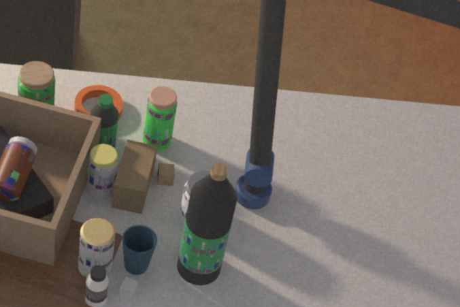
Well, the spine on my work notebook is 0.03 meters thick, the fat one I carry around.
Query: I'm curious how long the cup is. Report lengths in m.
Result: 0.1 meters
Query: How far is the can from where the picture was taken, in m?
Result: 2.18 meters
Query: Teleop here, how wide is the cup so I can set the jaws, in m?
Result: 0.06 meters
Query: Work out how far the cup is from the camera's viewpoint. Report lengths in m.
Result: 2.31 meters
